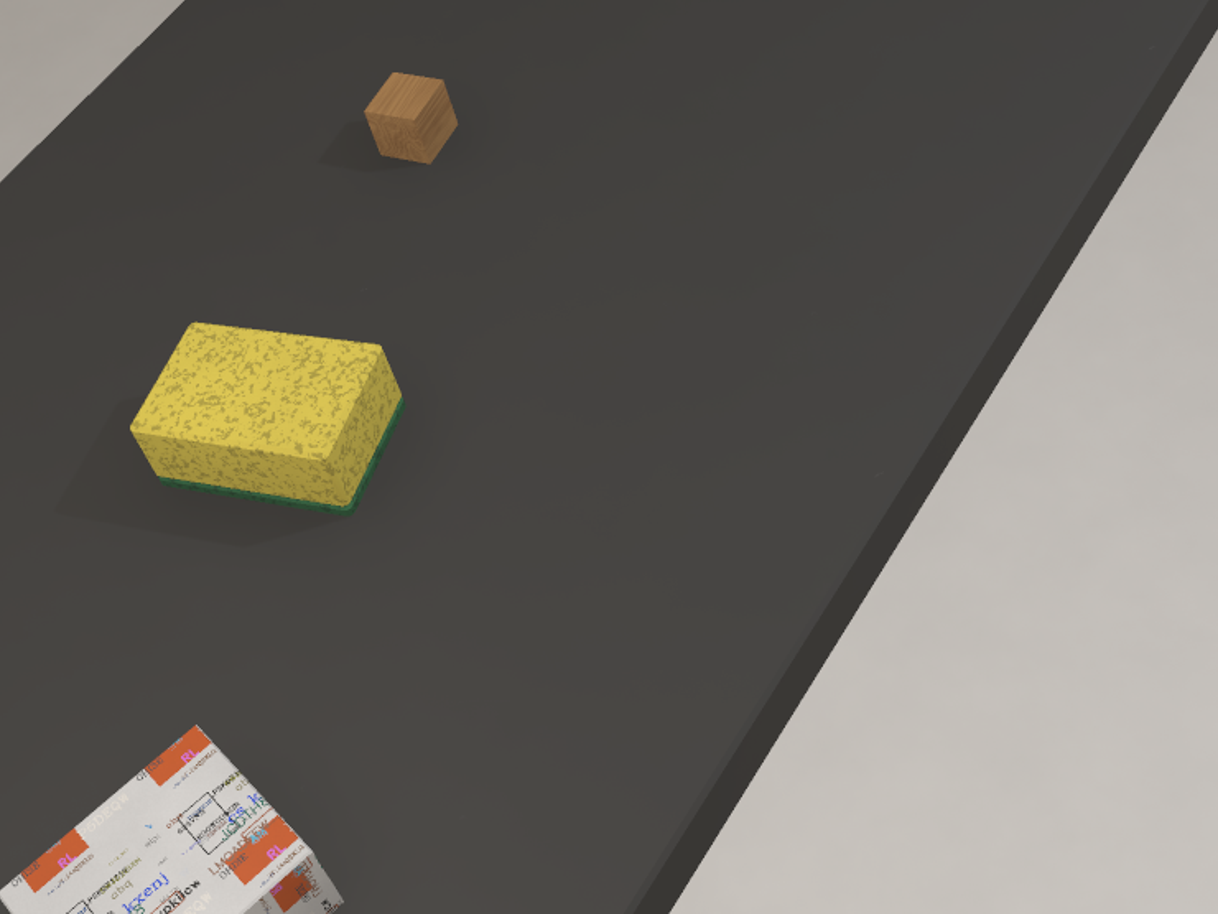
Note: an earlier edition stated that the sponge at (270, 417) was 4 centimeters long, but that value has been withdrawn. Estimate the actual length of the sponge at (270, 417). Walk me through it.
Depth ≈ 83.3 cm
Endpoints: (149, 395), (391, 435)
Span in the image = √((391 - 149)² + (435 - 395)²) = 245 px
Focal length ≈ 1970 px
Physical span = depth × span in the image / focal length = 83.3 × 245 / 1970 = 10.4 cm
